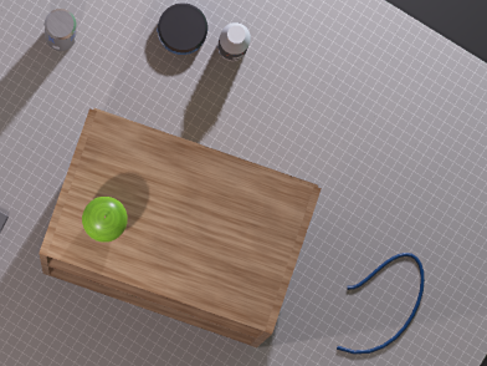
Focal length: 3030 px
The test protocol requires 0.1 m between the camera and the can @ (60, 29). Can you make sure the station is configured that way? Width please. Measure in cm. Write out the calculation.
Depth ≈ 502.8 cm
Opposite edges: (45, 29), (76, 29)
Apparent span = 76 - 45 = 31 px
True span = depth × apparent span / focal length = 502.8 × 31 / 3030 = 5.1 cm
